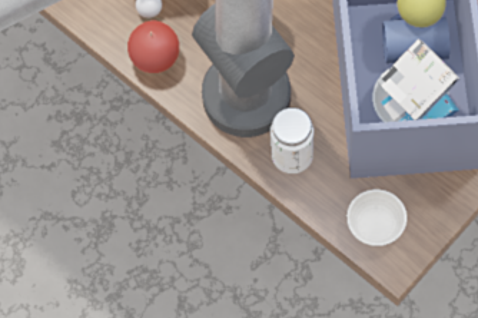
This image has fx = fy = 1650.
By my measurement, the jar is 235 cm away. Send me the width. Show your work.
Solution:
Depth ≈ 235.0 cm (your figure)
Edge pixels: (272, 140), (312, 140)
Size in pixels = 312 - 272 = 40 px
Real size = depth × size in pixels / focal length = 235.0 × 40 / 1650 = 5.7 cm
